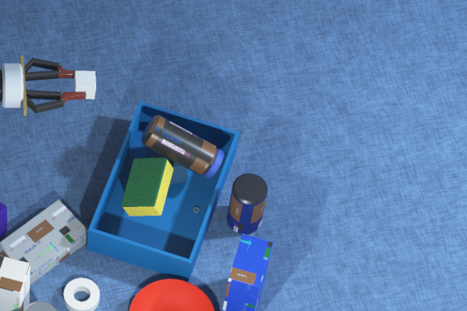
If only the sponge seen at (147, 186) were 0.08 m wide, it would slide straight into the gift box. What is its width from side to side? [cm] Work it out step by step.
Depth ≈ 407.4 cm
Edge pixels: (128, 181), (167, 192)
Span in the image = √((167 - 128)² + (192 - 181)²) = 41 px
Focal length ≈ 2200 px
Physical span = depth · span in the image / focal length = 407.4 · 41 / 2200 = 7.6 cm
